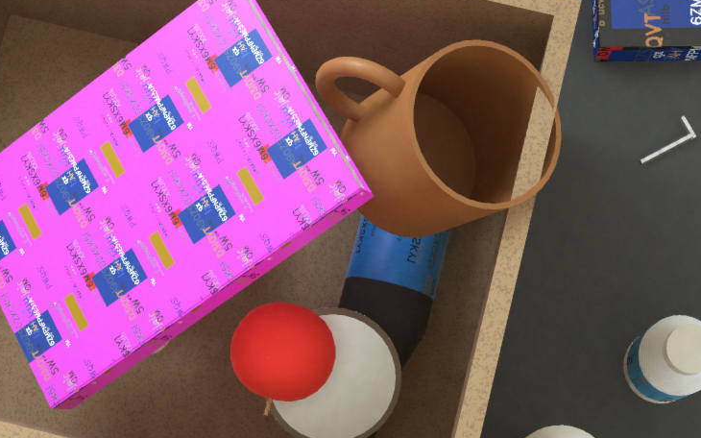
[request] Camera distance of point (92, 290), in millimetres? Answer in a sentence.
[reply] Point (92, 290) has a depth from the camera of 693 millimetres.
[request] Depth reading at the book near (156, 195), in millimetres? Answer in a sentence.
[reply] In camera coordinates, the book near (156, 195) has a depth of 687 millimetres.
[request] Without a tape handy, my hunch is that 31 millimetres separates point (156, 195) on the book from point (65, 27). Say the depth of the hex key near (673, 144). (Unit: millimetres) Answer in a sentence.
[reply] The hex key near (673, 144) has a depth from the camera of 876 millimetres.
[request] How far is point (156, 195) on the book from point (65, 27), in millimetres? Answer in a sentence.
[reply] The Euclidean distance from point (156, 195) on the book to point (65, 27) measures 282 millimetres.
